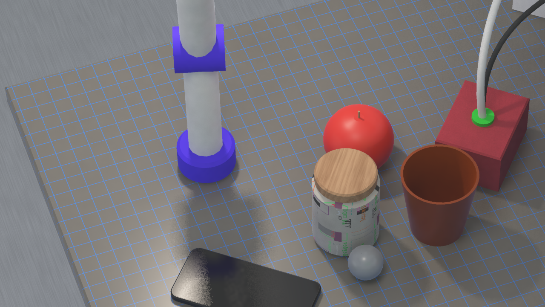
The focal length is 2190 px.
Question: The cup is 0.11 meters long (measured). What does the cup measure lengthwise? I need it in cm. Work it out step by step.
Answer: Actual size ≈ 11.0 cm (your figure)
So the length is 11.0 cm.
